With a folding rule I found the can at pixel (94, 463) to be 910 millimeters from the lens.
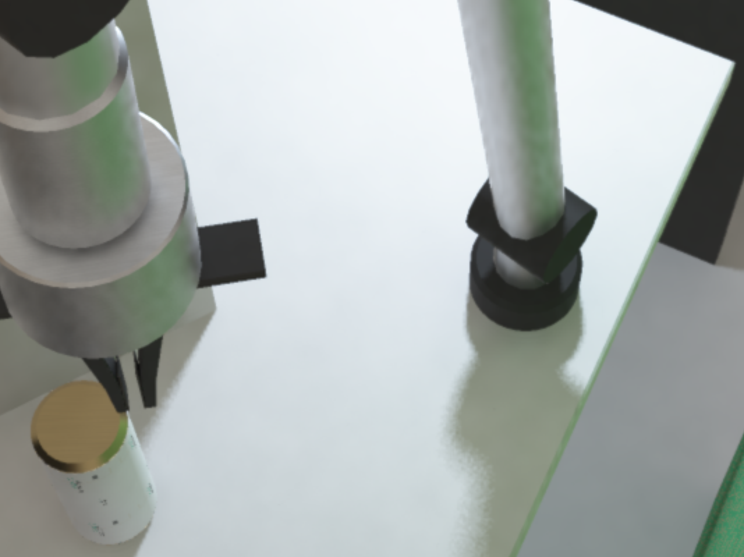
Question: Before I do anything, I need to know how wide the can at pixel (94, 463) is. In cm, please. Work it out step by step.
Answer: Depth = 91.0 cm (as stated)
Edge pixels: (53, 484), (137, 441)
Size in pixels = sqrt((137 - 53)^2 + (484 - 441)^2) = 94 px
Focal length: about 1780 px
Actual size = depth * size in pixels / focal length = 91.0 * 94 / 1780 = 4.8 cm
